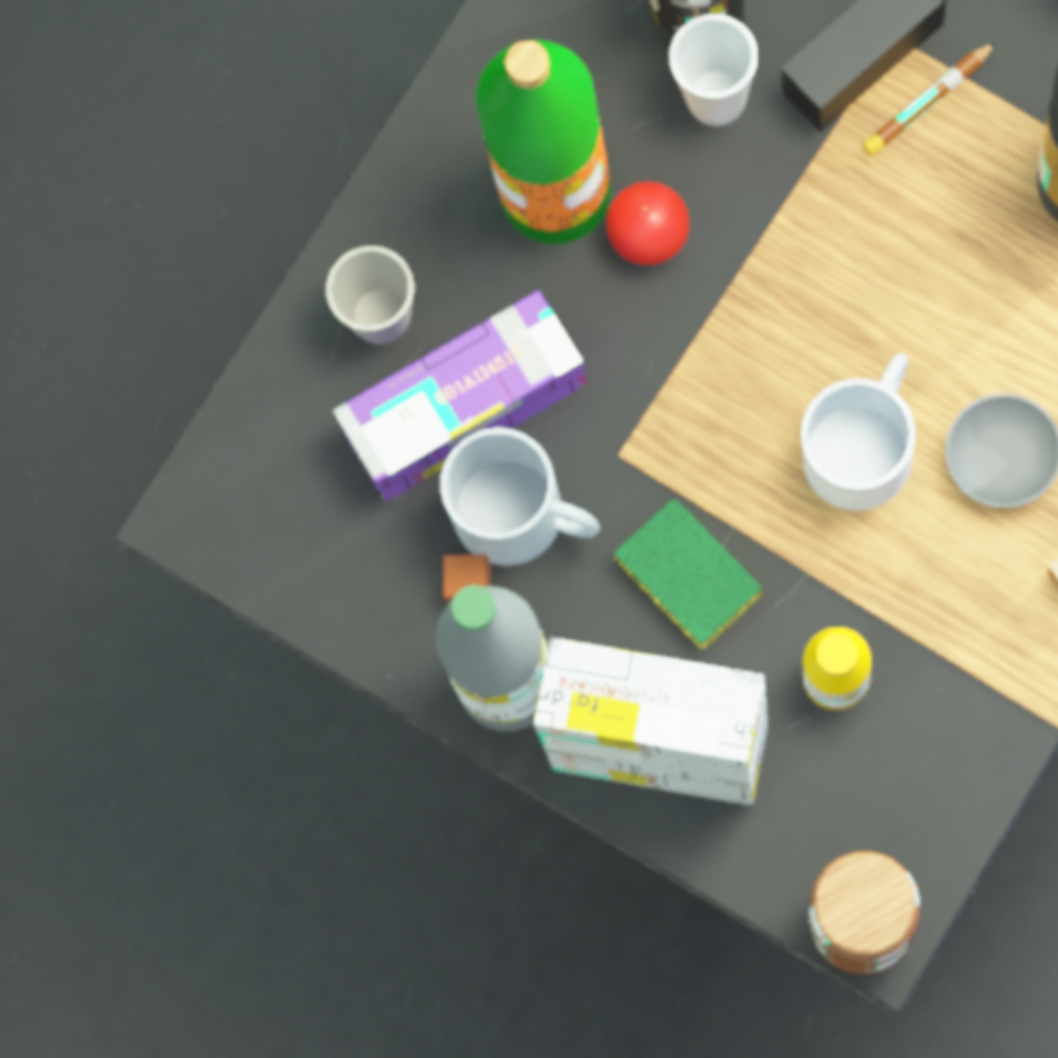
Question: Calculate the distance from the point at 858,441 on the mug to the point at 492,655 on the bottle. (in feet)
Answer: 1.3 ft or so.

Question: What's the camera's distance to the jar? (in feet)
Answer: About 9.2 ft from the camera.

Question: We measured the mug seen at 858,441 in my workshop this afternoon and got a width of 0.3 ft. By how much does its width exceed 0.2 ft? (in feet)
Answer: That would be 0.1 ft.

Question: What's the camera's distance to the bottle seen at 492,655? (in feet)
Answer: 9.3 ft from the camera.

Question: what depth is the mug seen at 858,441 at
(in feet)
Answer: Depth: 10.1 ft.

